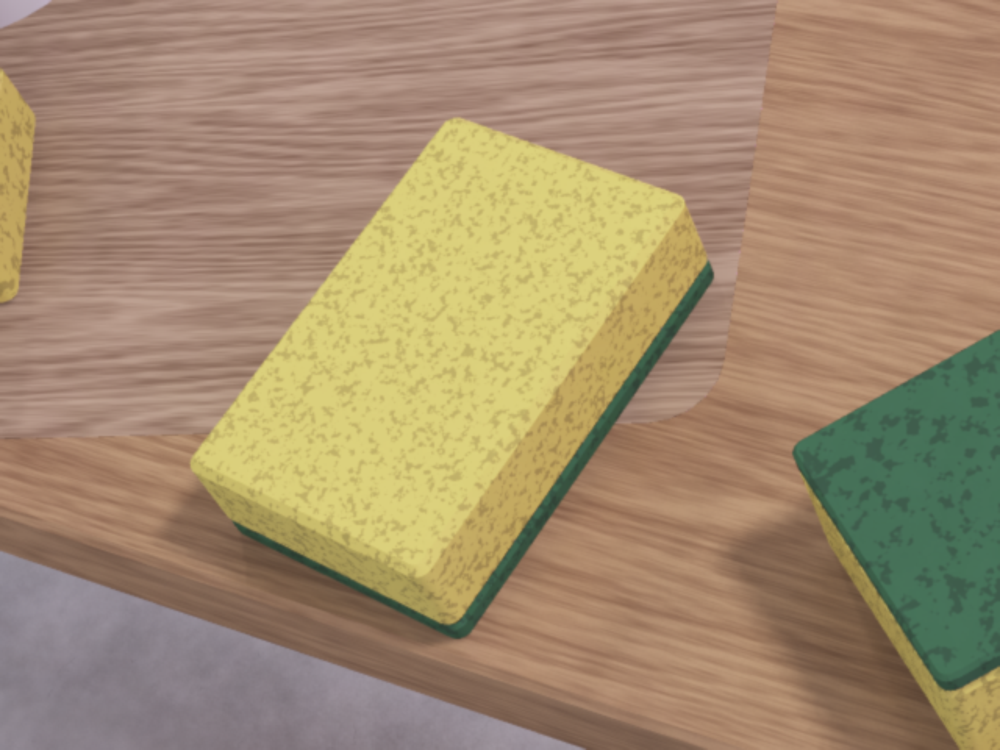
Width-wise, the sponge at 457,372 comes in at 8 centimeters.
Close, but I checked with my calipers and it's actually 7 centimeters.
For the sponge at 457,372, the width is 7 centimeters.
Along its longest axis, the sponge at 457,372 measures 11 centimeters.
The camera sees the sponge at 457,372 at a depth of 53 centimeters.
